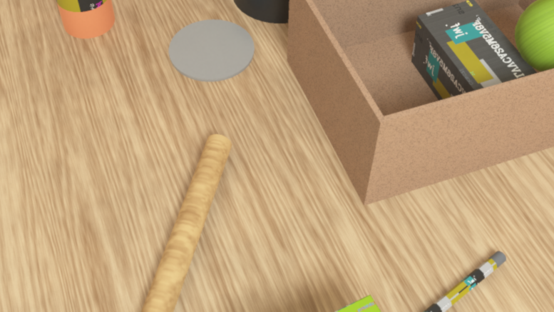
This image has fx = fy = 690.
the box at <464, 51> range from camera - 67.1cm.
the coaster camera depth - 77cm.
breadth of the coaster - 9.5cm.
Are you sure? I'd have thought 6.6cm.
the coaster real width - 9.5cm.
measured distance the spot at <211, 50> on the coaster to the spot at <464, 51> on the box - 27.3cm.
